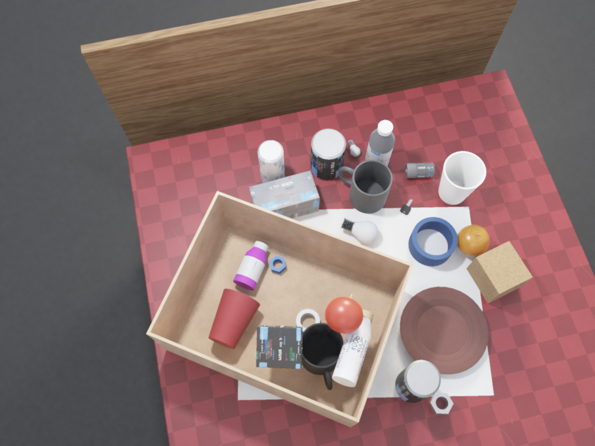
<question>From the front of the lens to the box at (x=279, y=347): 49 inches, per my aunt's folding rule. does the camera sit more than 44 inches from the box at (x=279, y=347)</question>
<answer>yes</answer>
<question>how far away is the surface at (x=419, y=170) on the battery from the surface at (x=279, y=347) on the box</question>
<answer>Straight line: 23 inches.</answer>
